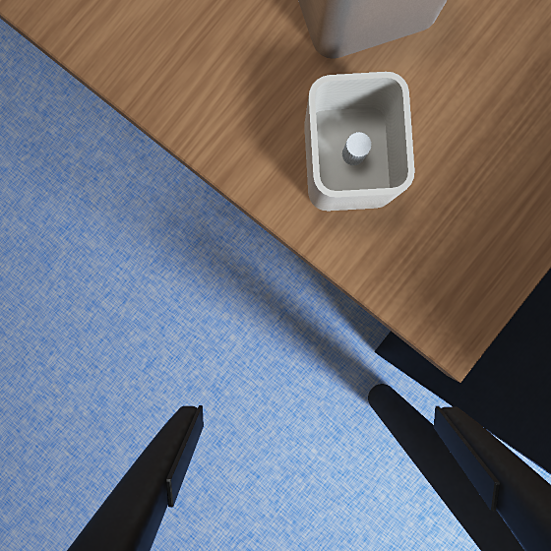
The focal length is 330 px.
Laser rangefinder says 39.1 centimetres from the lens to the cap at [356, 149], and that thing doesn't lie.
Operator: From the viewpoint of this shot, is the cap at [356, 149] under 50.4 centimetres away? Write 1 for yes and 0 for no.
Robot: 1
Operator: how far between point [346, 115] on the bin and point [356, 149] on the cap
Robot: 6.2 centimetres
